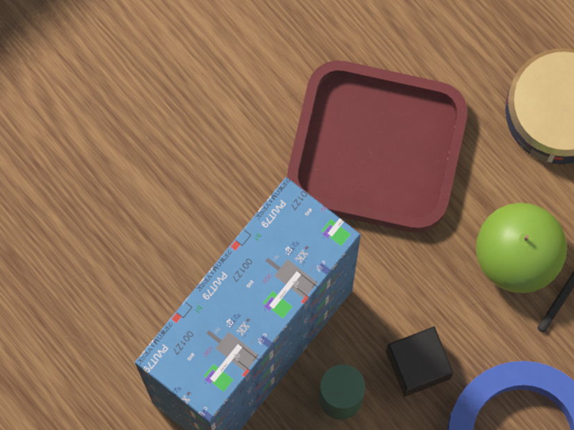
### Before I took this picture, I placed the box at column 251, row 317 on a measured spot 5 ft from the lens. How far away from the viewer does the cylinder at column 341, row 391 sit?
approx. 5.4 ft

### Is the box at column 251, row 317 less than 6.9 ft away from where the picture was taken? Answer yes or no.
yes

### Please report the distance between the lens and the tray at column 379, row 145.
approx. 5.8 ft

